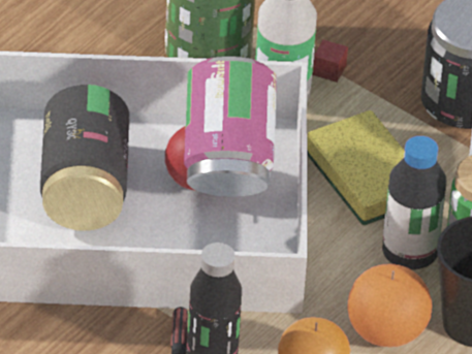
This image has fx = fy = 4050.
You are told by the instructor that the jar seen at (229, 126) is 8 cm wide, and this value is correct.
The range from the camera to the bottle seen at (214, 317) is 358 cm.
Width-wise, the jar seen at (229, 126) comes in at 8 cm.
